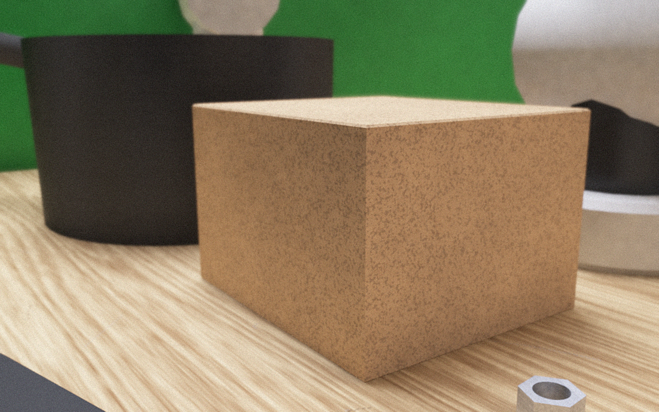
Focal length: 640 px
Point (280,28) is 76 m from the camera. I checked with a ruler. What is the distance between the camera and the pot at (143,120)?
About 34.2 cm
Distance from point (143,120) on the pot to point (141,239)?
About 6.7 cm
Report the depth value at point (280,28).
It looks closer to 75.8 cm, so I'd double-check that 76 m.
